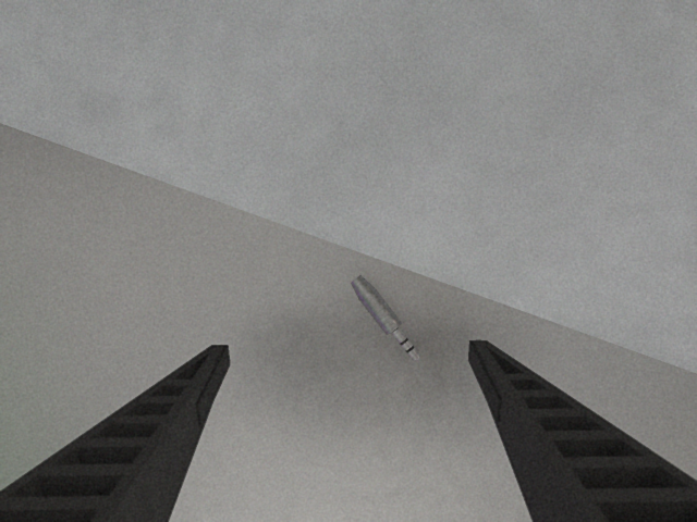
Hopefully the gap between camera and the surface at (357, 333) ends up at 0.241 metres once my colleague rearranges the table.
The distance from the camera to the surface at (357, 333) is 0.181 metres.
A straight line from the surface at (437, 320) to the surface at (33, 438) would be 0.168 metres long.
